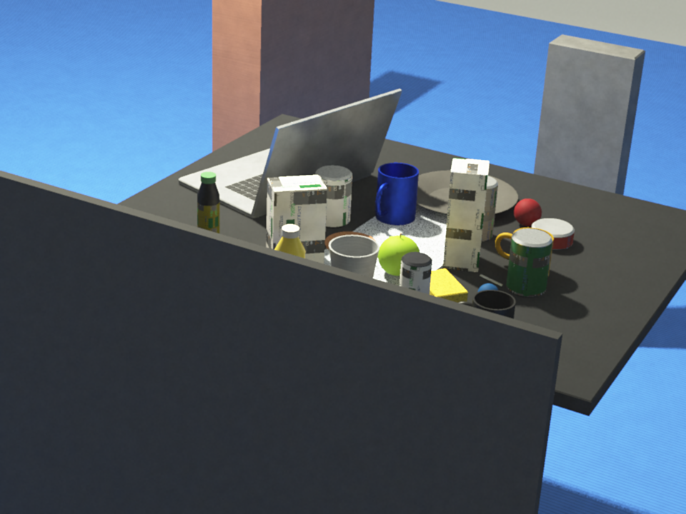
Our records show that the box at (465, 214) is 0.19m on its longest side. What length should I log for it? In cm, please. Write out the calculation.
Real size ≈ 19.0 cm (your figure)
So the length is 19.0 cm.
